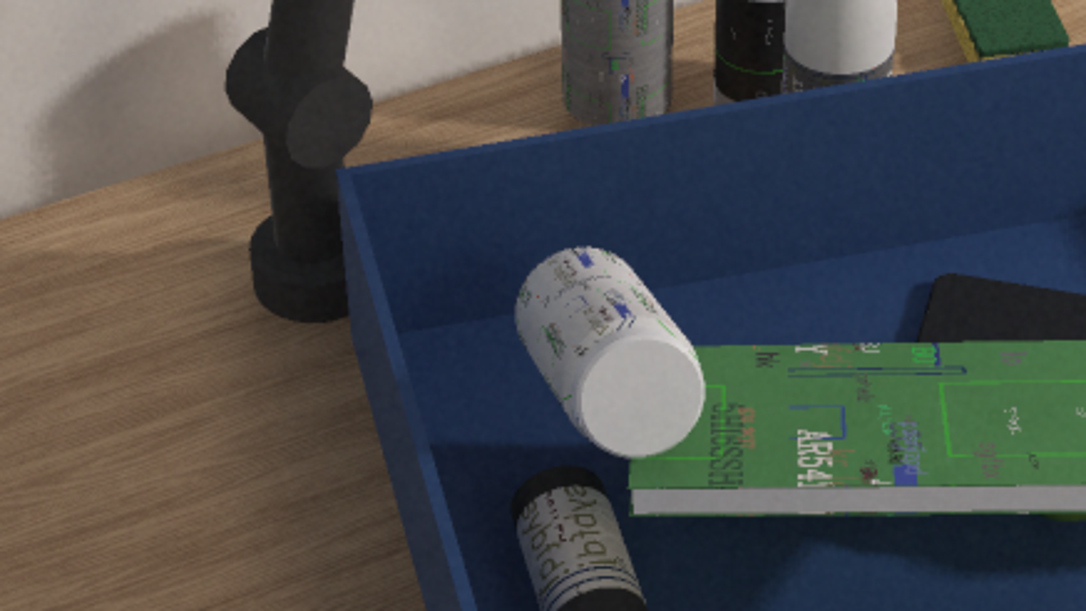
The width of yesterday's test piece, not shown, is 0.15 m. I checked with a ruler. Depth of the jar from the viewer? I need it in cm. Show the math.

Real size ≈ 6.3 cm
Opposite edges: (553, 390), (665, 315)
Apparent size = √((665 - 553)² + (390 - 315)²) = 135 px
Focal length ≈ 2870 px
Distance from the camera = focal length × real size / apparent size = 2870 × 6.3 / 135 = 133.9 cm
